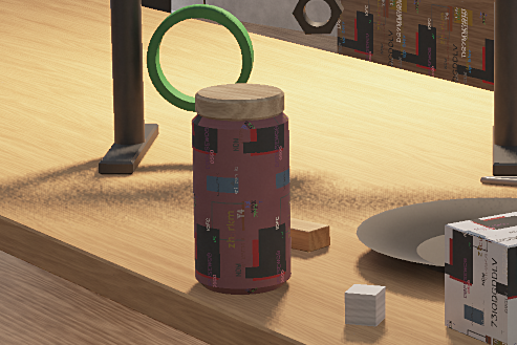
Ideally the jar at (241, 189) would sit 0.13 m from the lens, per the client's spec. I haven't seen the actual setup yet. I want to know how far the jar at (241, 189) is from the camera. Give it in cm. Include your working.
Actual size: about 14.8 cm
Edge pixels: (239, 84), (243, 293)
Size in the image = sqrt((243 - 239)^2 + (293 - 84)^2) = 209 px
Focal length: about 2320 px
Depth = focal length * actual size / size in the image = 2320 * 14.8 / 209 = 164.3 cm
